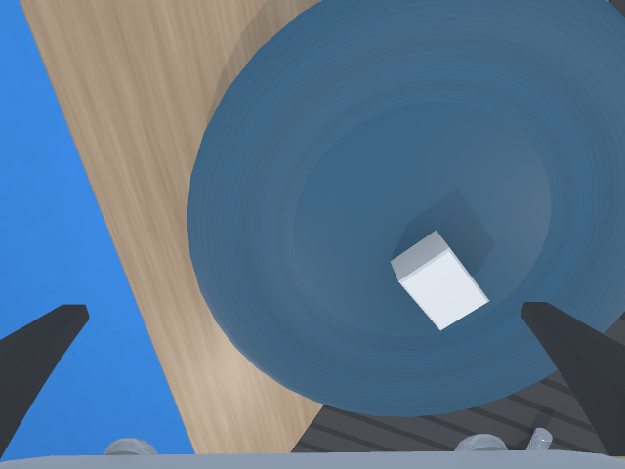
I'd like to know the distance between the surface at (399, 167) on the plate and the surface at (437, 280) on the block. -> About 54 mm
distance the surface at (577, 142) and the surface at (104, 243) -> About 1181 mm
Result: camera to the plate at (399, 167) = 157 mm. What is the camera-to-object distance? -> 157 mm
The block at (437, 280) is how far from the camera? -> About 158 mm
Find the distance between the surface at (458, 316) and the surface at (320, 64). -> About 118 mm
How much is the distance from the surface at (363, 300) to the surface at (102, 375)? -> About 1310 mm
